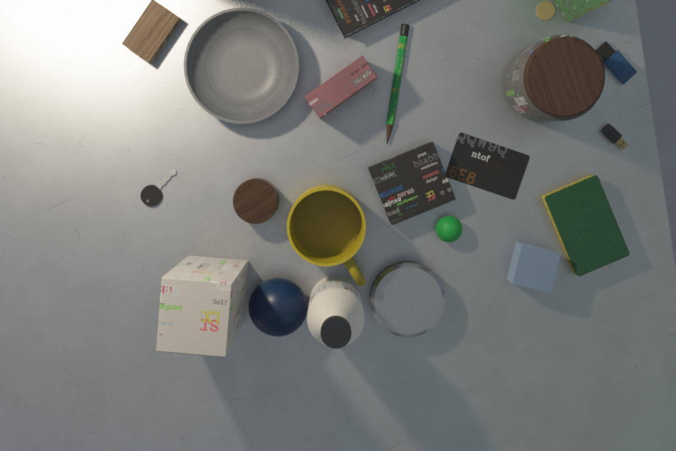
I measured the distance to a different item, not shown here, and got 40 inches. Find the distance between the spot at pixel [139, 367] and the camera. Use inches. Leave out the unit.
55
